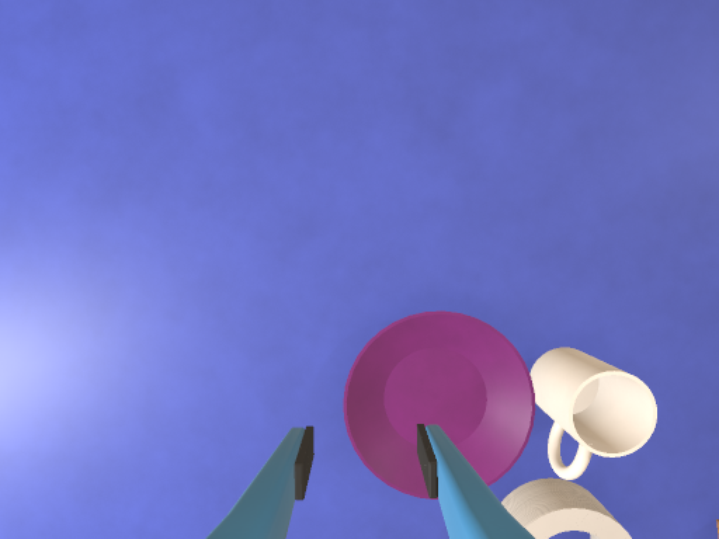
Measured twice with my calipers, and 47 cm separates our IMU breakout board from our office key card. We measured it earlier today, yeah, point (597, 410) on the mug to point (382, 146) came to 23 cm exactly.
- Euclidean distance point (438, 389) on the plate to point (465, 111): 19.3 cm
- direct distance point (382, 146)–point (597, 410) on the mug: 23 cm
